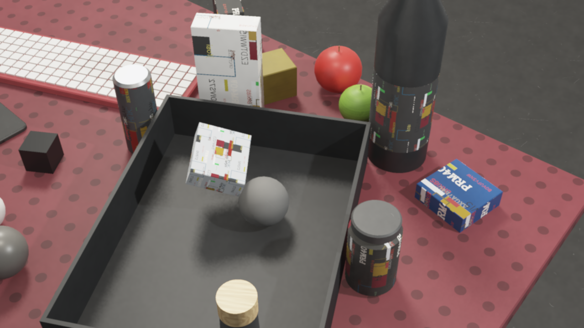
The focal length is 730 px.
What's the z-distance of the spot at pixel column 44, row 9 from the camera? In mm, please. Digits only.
1369
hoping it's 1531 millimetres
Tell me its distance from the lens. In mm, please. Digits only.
1369
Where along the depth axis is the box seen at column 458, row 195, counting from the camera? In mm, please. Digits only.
973
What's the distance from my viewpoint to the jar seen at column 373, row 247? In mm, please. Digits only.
822
